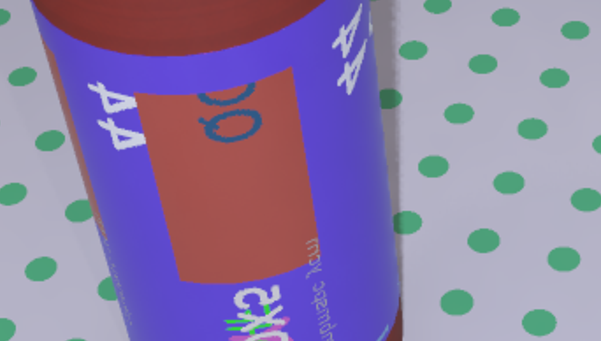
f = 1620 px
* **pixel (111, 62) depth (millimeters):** 312
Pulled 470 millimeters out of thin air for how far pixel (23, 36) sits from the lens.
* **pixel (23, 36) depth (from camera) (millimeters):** 516
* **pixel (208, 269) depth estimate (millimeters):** 351
